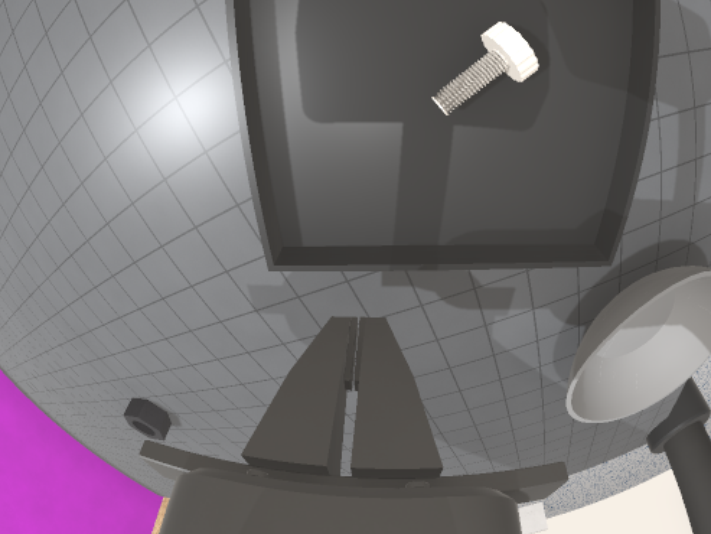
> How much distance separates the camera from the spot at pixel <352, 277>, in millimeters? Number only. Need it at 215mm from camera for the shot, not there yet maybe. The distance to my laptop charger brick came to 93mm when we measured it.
151
